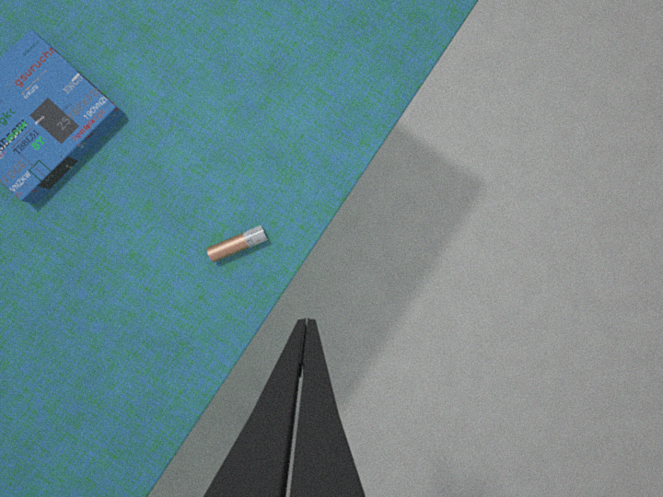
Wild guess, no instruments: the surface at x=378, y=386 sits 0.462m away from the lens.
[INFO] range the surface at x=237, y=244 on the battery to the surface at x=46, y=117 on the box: 0.241m
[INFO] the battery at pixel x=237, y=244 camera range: 0.399m
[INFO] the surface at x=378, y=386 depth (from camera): 1.046m
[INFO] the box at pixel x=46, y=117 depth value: 0.387m
